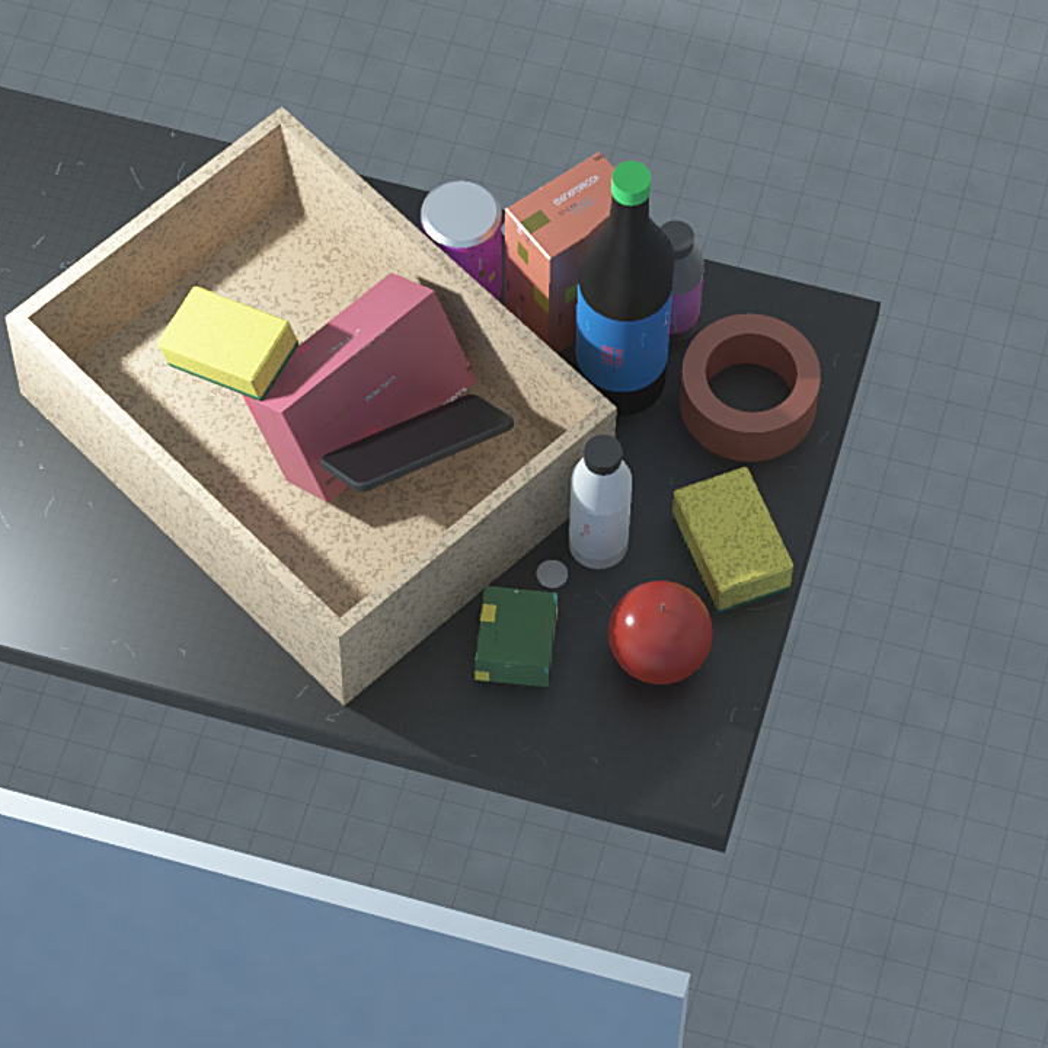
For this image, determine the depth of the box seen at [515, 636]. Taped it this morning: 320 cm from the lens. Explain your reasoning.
Distance ≈ 320.0 cm (as stated)
No estimate is needed, so the answer is 320.0 cm.
